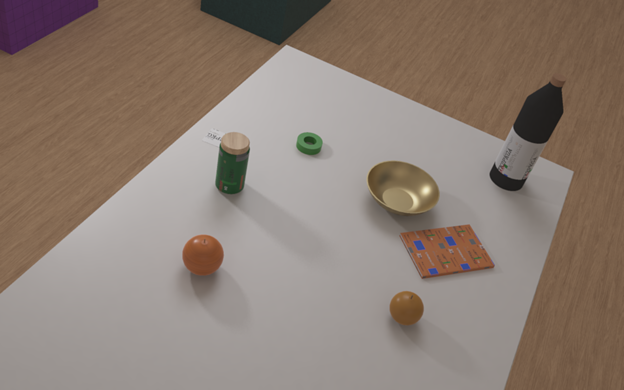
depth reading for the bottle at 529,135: 5.1 ft
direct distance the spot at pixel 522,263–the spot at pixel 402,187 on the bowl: 1.1 ft
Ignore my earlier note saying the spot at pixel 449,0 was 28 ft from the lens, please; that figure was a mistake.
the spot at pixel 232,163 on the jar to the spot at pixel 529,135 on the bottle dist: 2.2 ft
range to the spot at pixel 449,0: 14.3 ft
